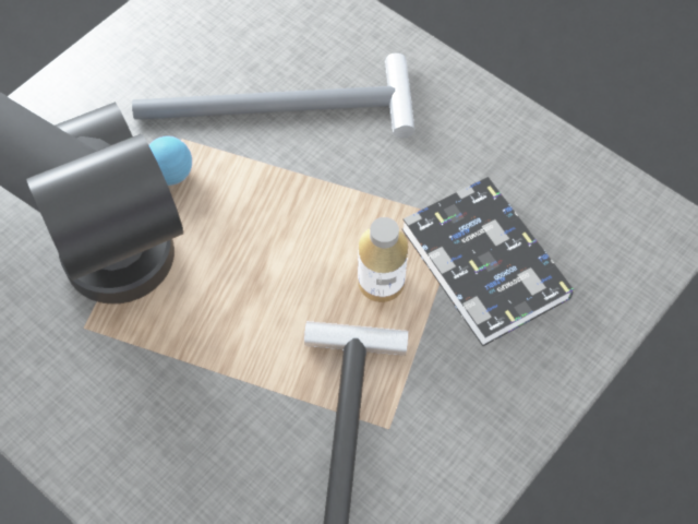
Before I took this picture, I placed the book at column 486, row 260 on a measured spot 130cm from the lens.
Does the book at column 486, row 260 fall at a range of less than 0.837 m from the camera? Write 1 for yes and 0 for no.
0

